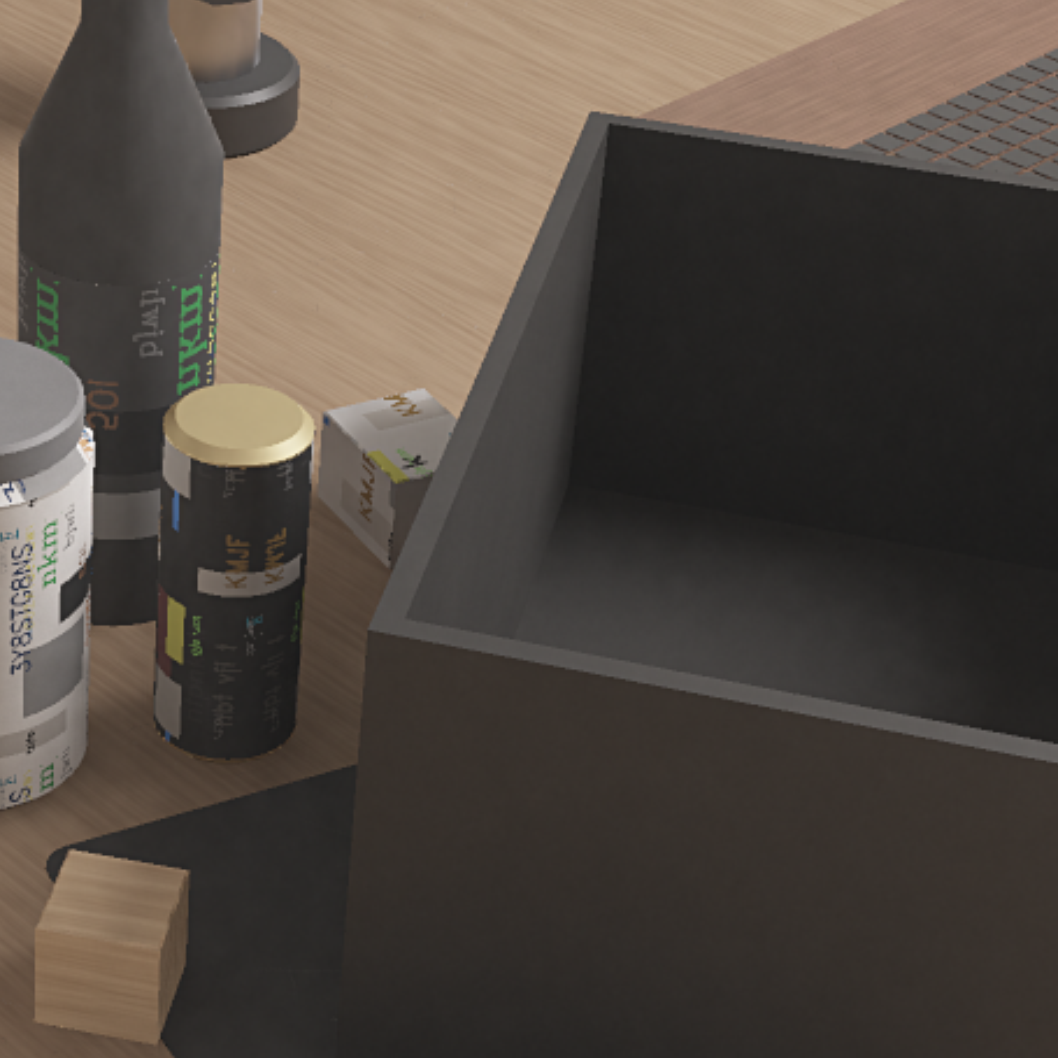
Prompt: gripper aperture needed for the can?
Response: 51 millimetres

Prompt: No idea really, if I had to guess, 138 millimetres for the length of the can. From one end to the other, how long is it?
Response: 139 millimetres

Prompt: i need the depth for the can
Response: 1049 millimetres

